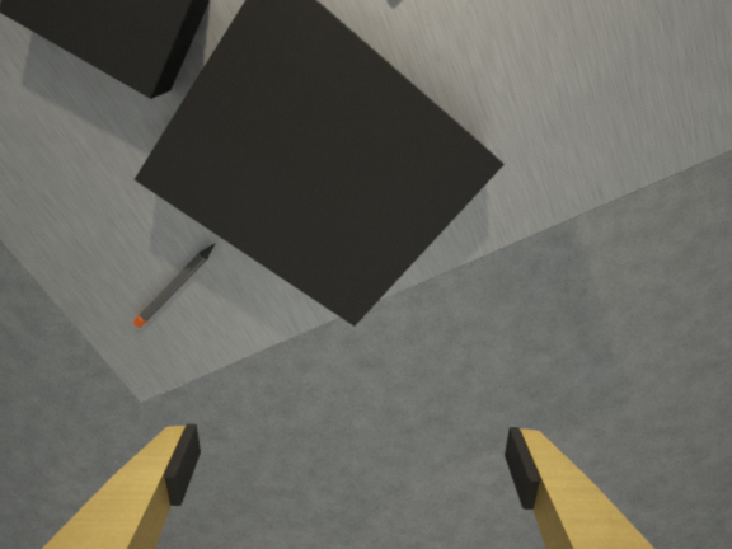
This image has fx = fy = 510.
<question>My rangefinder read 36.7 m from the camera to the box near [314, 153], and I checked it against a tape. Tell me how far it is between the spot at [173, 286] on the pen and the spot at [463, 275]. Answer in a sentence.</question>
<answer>My estimate is 110.7 cm.</answer>
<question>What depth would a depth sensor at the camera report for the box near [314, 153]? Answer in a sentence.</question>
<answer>Roughly 36.7 cm. The 36.7 m figure must have the wrong number or unit.</answer>
